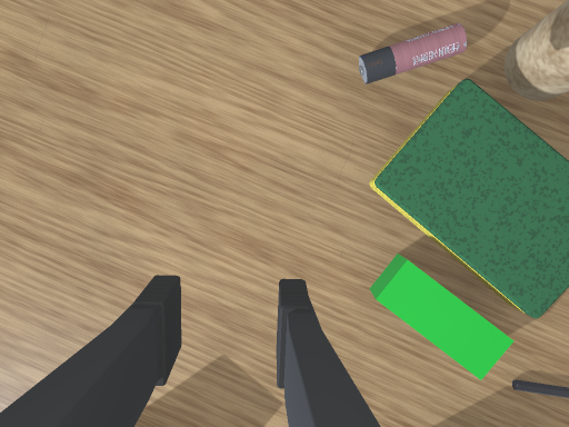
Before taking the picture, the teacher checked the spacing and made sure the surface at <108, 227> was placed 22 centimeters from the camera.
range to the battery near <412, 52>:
19.2 centimeters
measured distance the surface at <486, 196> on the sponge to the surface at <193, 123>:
14.9 centimeters
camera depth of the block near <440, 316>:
18.7 centimeters
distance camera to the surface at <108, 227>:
22 centimeters
